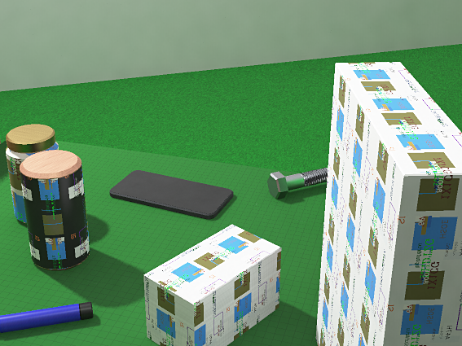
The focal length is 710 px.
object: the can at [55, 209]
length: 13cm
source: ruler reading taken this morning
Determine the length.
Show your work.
Physical size = 13.0 cm (as stated)
Answer: 13.0 cm
